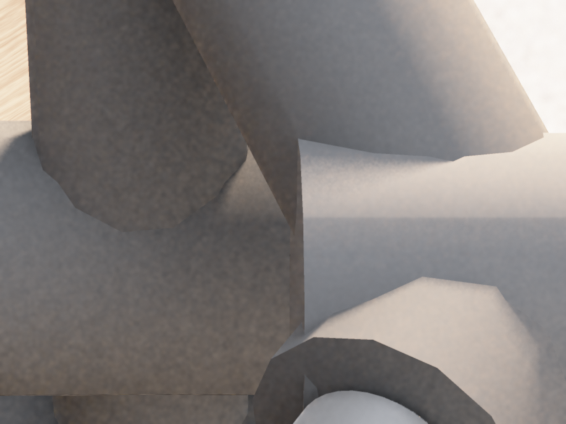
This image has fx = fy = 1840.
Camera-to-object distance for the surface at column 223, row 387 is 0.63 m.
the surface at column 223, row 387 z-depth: 0.63 m
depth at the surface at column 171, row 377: 0.623 m
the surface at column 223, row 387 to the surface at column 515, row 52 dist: 0.196 m
